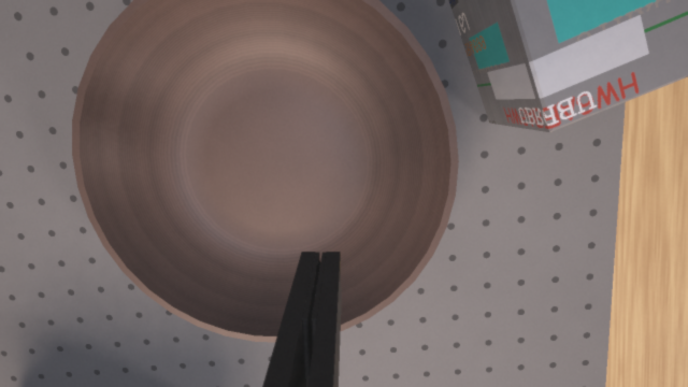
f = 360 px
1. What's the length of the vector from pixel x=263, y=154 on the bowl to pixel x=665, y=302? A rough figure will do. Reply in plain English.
Between pixel x=263, y=154 on the bowl and pixel x=665, y=302, the distance is 9 inches.
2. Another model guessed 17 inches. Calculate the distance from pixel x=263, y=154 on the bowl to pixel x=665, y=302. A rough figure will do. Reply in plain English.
As the crow flies, pixel x=263, y=154 on the bowl to pixel x=665, y=302 is 9 inches.
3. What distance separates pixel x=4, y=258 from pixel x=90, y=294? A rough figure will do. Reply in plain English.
A straight line from pixel x=4, y=258 to pixel x=90, y=294 would be 2 inches long.
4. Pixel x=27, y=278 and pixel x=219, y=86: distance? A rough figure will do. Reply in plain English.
Measured in 3D, the distance from pixel x=27, y=278 to pixel x=219, y=86 is 6 inches.
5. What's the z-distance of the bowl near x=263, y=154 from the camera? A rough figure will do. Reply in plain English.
Relative to the camera, the bowl near x=263, y=154 sits at a depth of 7 inches.
